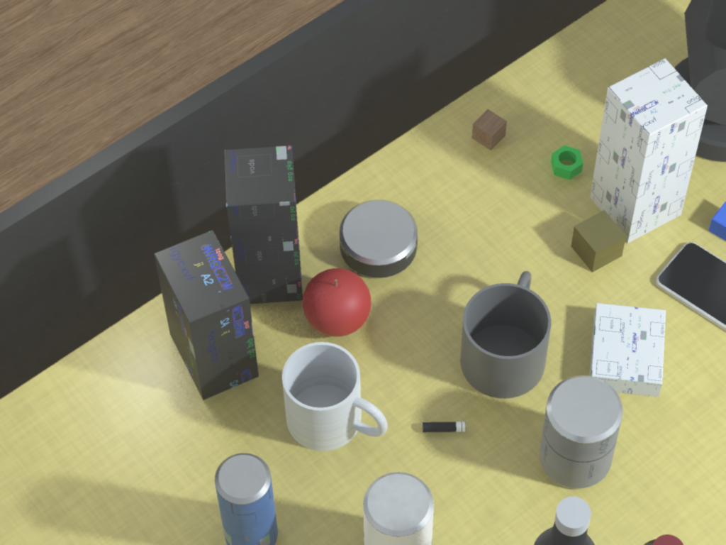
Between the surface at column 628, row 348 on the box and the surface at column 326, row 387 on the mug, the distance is 0.32 metres.
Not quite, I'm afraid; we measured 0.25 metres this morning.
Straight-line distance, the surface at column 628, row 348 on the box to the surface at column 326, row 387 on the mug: 0.25 metres.
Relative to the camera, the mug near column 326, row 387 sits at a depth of 1.51 metres.
